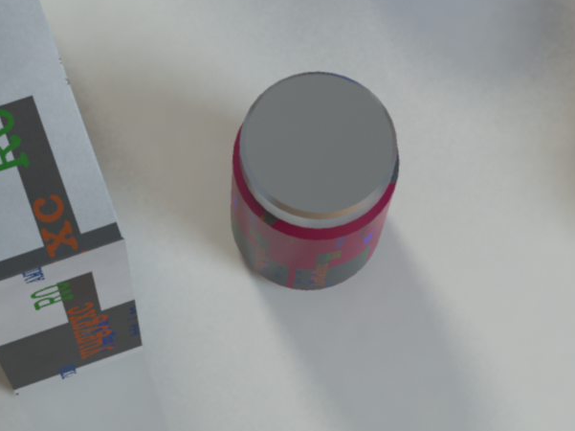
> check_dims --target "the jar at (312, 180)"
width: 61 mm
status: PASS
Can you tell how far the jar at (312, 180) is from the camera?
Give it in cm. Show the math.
True span = 6.1 cm (from the question)
Edges: (232, 175), (395, 186)
Apparent span = sqrt((395 - 232)^2 + (186 - 175)^2) = 163 px
Focal length ≈ 1700 px
Depth = focal length * true span / apparent span = 1700 * 6.1 / 163 = 63.6 cm
